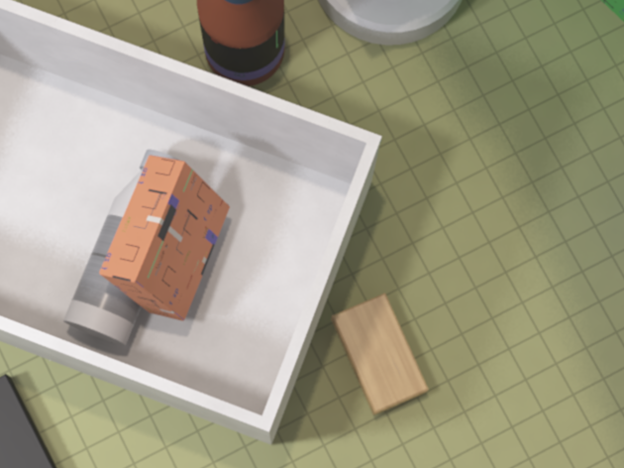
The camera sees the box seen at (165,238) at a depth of 37.8 inches.
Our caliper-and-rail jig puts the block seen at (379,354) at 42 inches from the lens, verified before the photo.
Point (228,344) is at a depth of 42.7 inches.
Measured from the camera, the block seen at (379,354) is 42 inches away.
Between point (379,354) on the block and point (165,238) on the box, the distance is 7.1 inches.
